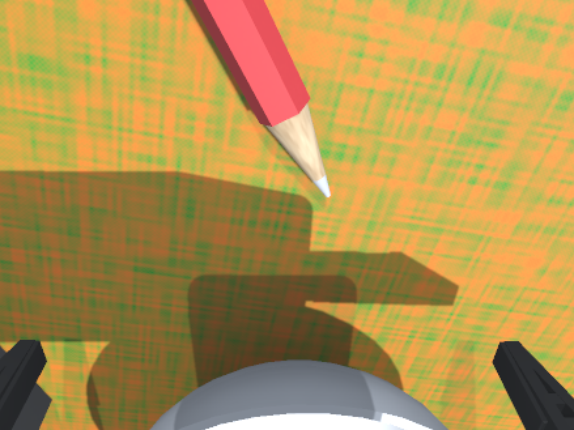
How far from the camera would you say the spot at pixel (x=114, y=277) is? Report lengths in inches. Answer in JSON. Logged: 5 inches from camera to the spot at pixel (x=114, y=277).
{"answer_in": 5}

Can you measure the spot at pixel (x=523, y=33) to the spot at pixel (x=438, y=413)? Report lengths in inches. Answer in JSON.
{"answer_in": 5}

